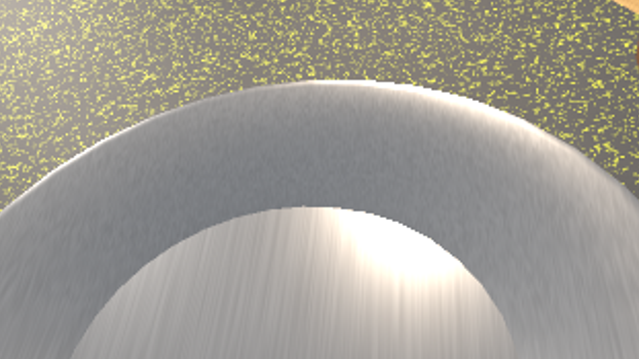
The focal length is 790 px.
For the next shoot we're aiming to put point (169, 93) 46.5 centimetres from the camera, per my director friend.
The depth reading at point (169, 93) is 30.9 centimetres.
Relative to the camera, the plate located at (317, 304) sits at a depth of 22.6 centimetres.
